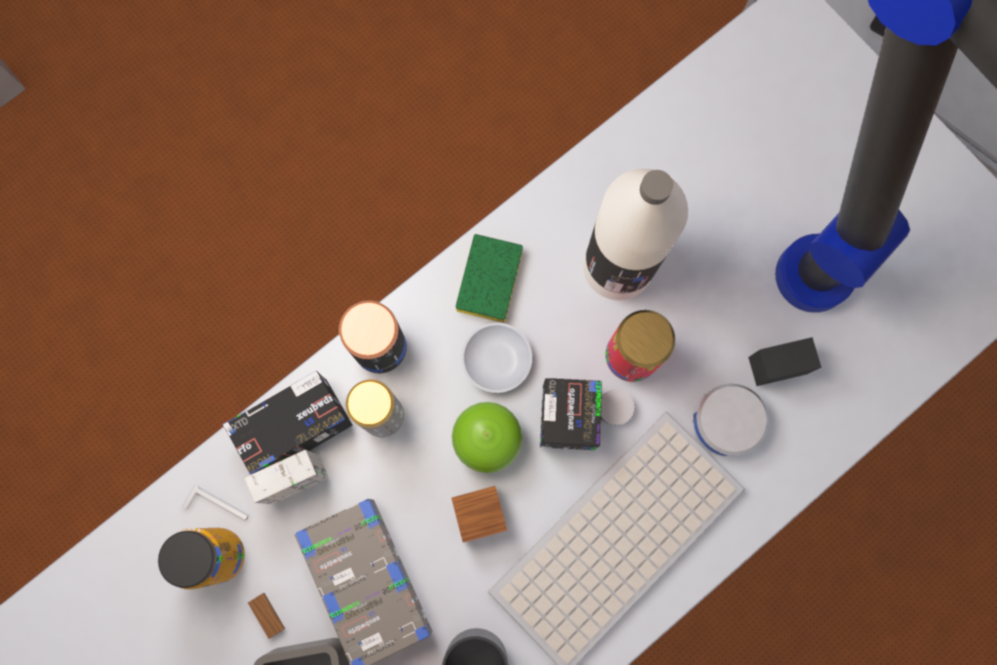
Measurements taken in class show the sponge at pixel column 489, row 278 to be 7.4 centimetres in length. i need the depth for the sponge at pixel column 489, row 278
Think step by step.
Physical span = 7.4 cm (as stated)
Endpoints: (479, 316), (498, 239)
Span in the image = √((498 − 479)² + (316 − 239)²) = 79 px
Focal length ≈ 1030 px
Distance from the camera = focal length × physical span / span in the image = 1030 × 7.4 / 79 = 96.5 cm
